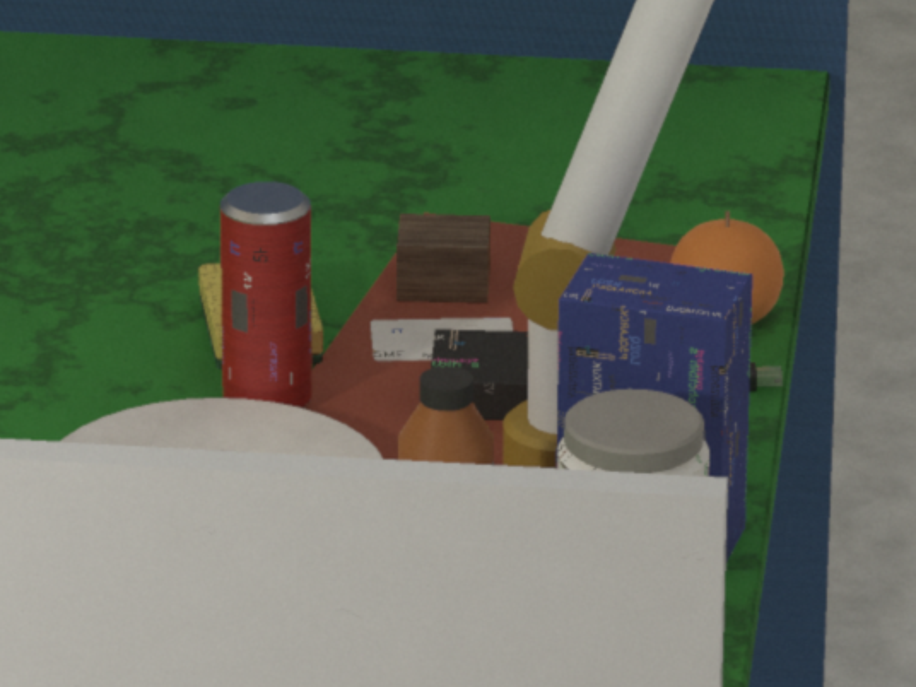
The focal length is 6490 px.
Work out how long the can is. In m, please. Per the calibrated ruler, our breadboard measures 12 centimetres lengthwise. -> 0.13 meters
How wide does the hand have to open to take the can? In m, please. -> 0.05 meters
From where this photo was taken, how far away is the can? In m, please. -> 3.8 meters
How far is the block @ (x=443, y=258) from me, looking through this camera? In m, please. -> 3.97 meters
